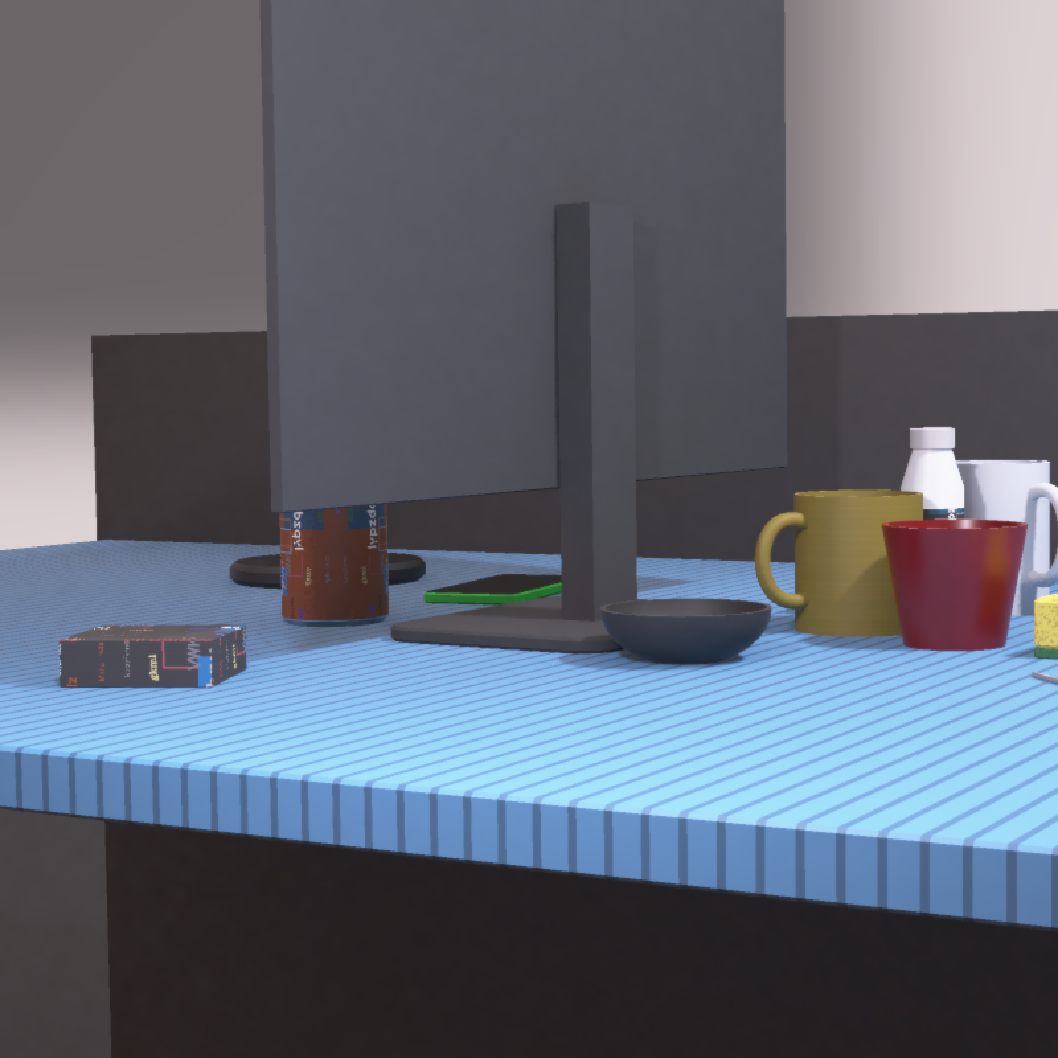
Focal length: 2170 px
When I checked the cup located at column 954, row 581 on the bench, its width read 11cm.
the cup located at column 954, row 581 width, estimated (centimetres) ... 11
